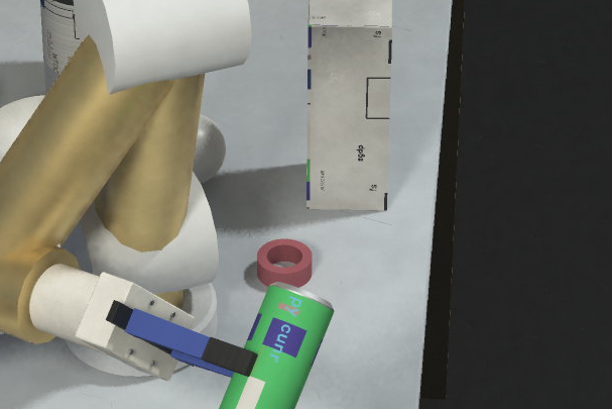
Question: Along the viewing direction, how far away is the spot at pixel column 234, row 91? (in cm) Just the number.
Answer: 284

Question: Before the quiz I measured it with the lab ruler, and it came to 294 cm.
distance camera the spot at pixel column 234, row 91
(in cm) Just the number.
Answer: 294

